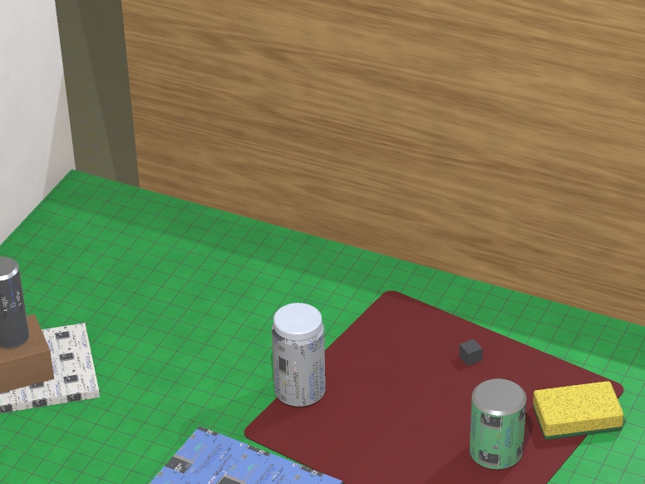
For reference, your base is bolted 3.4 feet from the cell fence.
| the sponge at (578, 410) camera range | 9.1 feet |
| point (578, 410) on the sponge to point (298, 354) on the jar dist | 1.3 feet |
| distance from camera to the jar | 9.1 feet |
